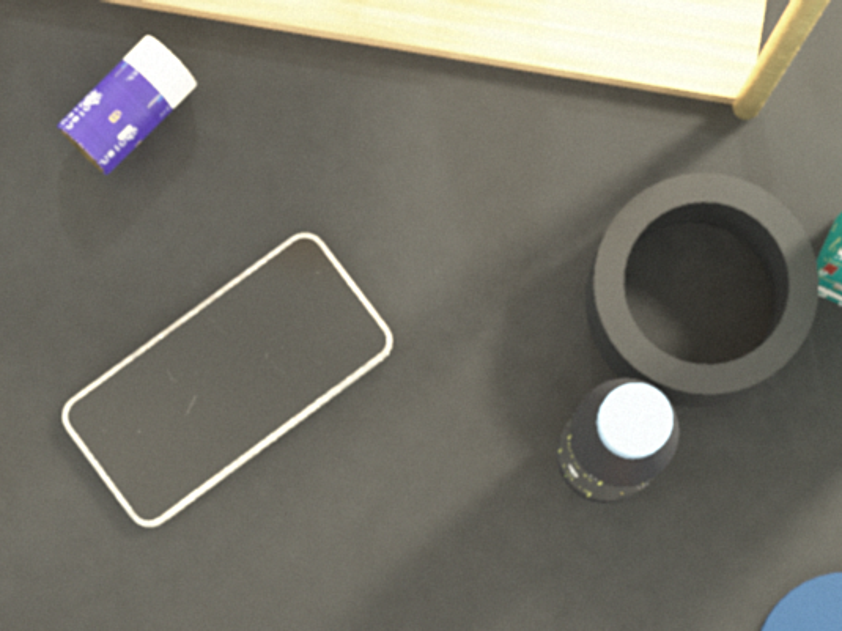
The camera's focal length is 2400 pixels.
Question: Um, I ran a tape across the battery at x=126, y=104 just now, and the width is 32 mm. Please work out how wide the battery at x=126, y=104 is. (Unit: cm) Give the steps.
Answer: True span = 3.2 cm (given)
There's nothing to calculate: the width is 3.2 cm.
